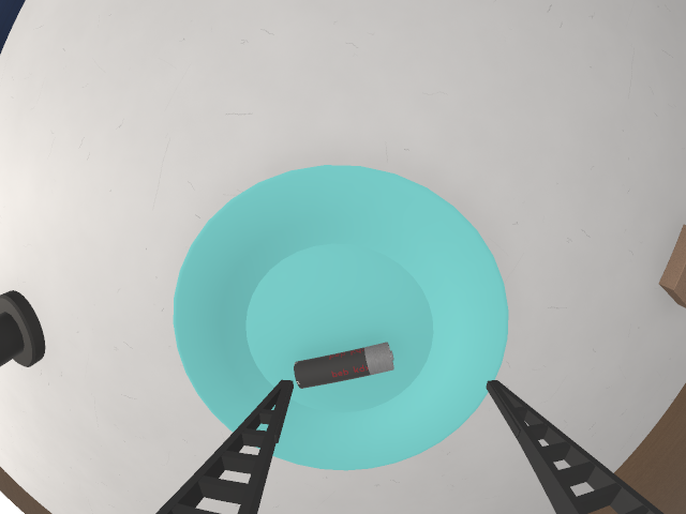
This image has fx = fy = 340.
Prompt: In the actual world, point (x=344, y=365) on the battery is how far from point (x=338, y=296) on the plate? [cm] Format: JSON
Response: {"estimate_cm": 4.9}

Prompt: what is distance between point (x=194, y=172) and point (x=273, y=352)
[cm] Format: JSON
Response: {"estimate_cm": 14.7}

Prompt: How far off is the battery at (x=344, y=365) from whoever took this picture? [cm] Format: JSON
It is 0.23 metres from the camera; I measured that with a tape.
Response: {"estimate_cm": 23}

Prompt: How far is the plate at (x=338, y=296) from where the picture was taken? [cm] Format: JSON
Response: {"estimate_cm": 23.9}

